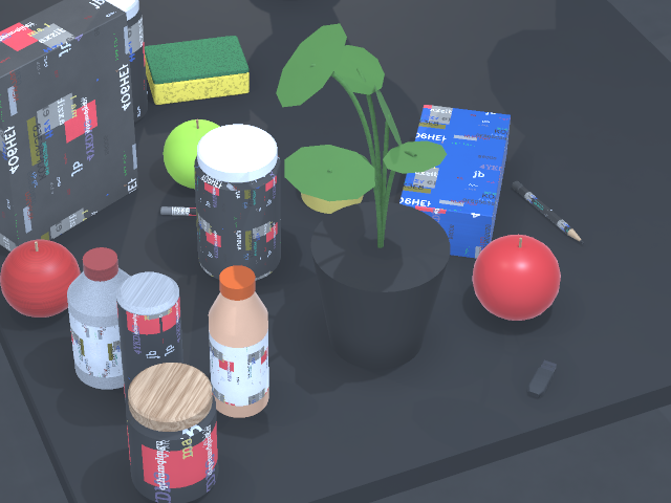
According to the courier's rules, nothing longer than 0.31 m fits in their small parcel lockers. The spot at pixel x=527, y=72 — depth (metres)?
1.93
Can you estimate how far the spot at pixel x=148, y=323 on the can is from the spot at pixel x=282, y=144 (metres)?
0.44
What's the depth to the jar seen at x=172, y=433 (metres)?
1.39
